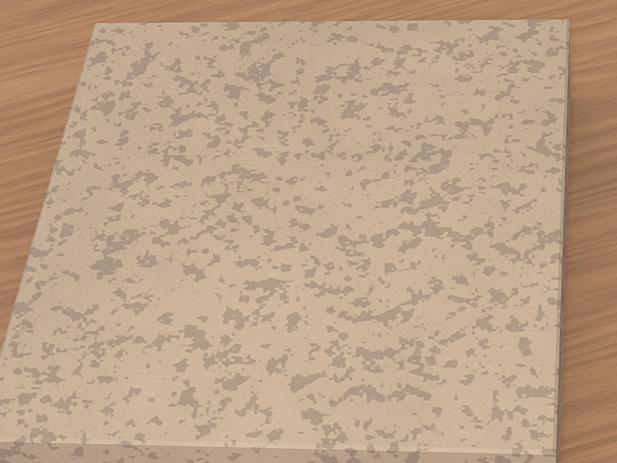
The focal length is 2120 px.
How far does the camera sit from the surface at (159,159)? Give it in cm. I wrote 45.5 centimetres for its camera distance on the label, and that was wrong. 58.9
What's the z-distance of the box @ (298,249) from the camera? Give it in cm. 55.7
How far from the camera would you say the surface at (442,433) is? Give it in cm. 50.7
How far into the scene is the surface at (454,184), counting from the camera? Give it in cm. 57
